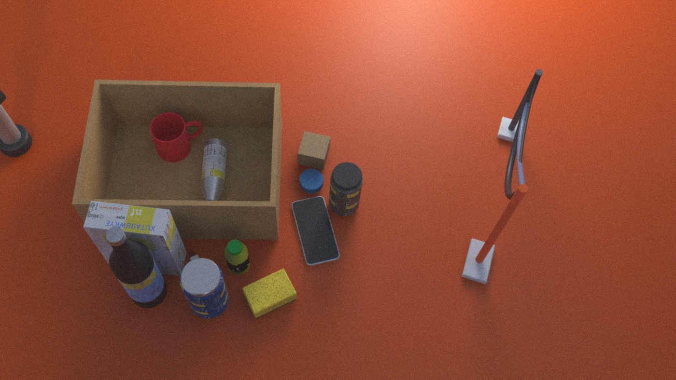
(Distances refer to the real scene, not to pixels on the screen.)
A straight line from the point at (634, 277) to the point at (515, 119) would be 44 centimeters long.
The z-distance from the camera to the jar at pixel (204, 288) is 132 centimeters.
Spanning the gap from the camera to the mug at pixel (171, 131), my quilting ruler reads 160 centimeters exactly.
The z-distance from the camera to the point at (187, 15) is 178 centimeters.
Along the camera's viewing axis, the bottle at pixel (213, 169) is 152 centimeters out.
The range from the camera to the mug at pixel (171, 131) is 160 centimeters.
